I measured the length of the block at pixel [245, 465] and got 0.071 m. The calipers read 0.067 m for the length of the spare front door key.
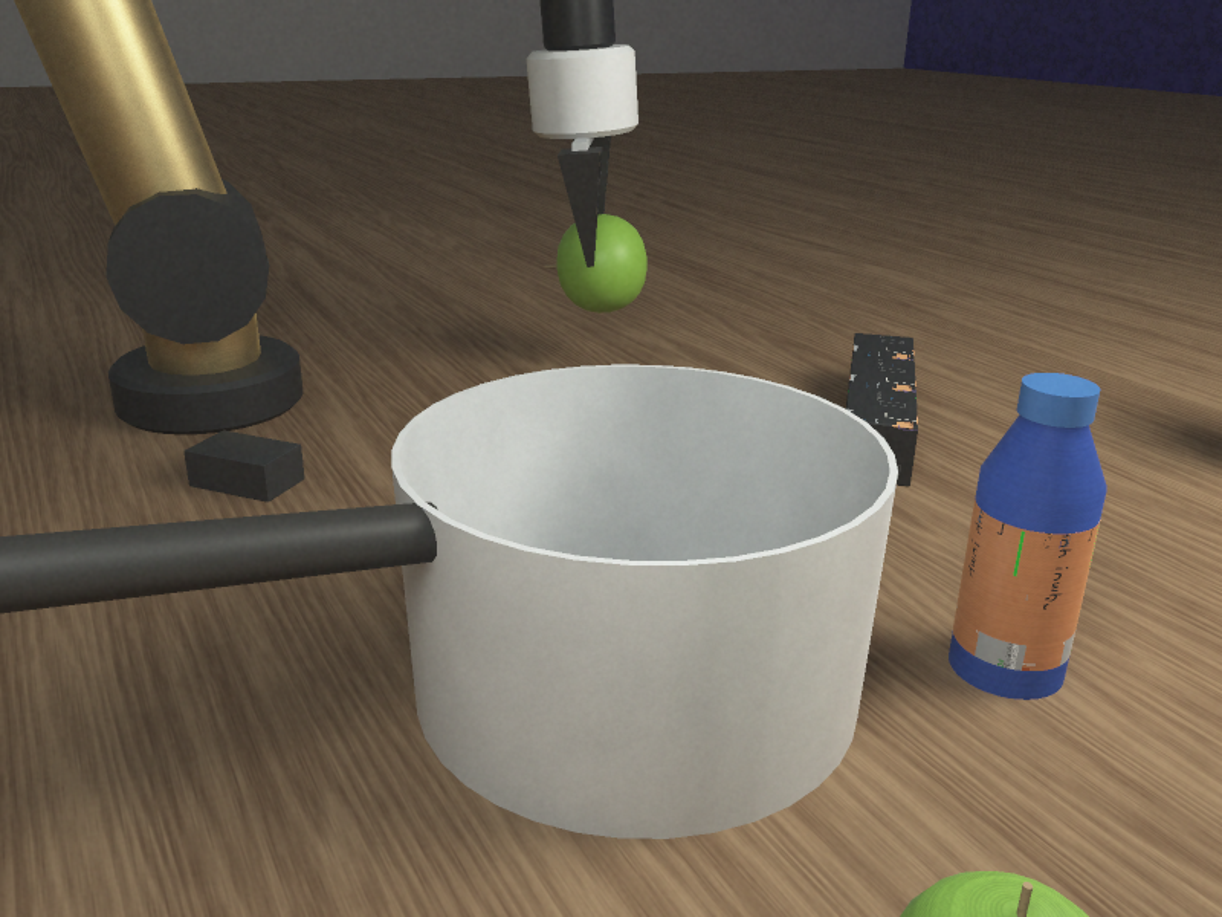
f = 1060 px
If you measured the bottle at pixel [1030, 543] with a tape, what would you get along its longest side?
approx. 0.144 m
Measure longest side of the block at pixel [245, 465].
0.071 m
